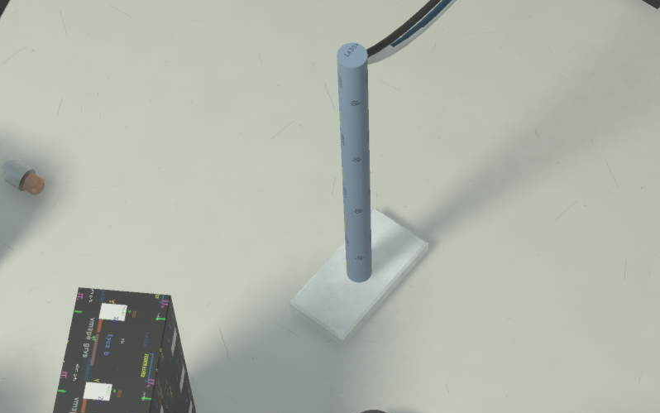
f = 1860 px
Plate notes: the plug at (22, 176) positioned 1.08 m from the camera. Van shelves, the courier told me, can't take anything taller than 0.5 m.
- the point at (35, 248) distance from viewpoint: 1.07 m
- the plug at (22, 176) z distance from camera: 1.08 m
